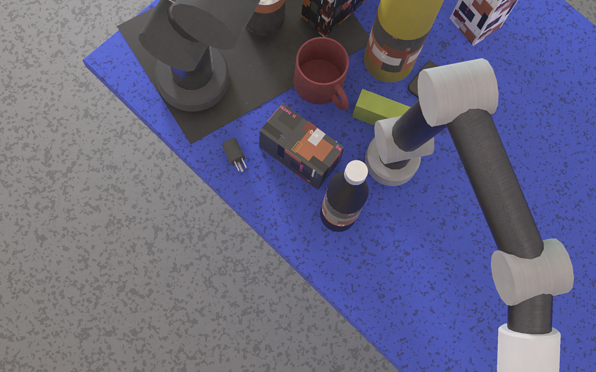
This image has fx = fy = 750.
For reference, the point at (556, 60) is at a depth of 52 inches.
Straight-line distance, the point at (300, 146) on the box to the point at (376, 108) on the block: 6 inches.
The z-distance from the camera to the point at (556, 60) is 52 inches.
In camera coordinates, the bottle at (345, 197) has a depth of 42 inches.
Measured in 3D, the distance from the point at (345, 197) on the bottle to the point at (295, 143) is 6 inches.
